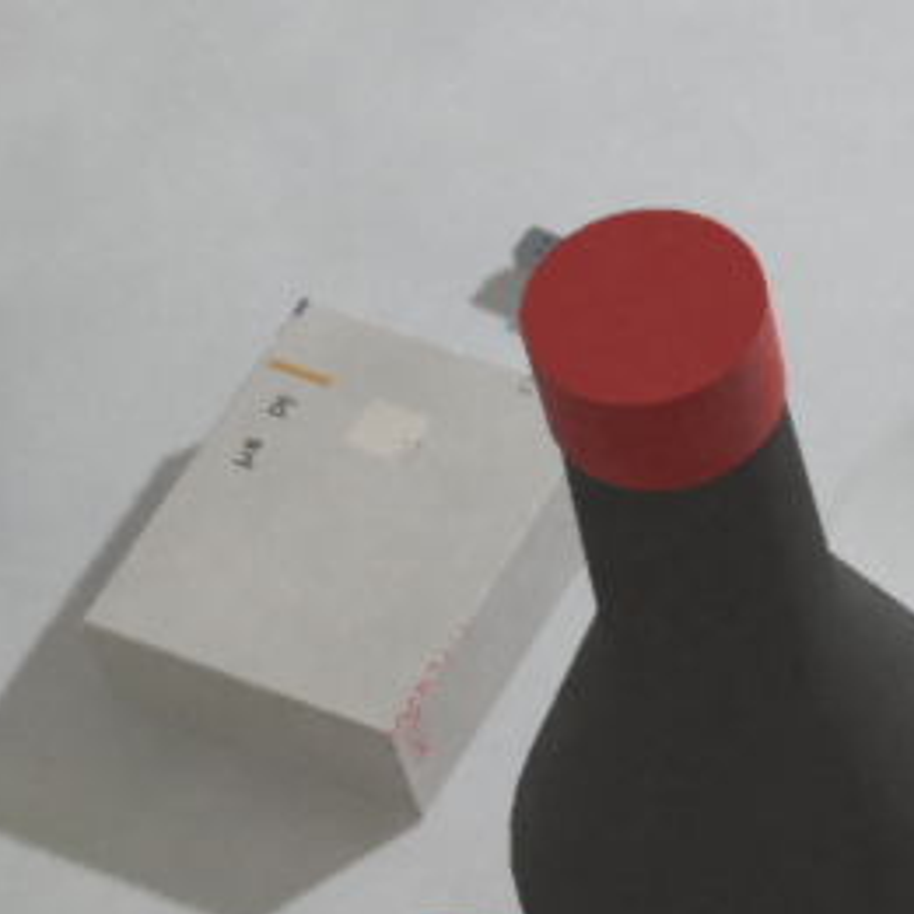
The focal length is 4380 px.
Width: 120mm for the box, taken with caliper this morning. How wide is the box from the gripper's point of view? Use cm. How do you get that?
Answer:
Physical size ≈ 12.0 cm (as stated)
There's nothing to calculate: the width is 12.0 cm.
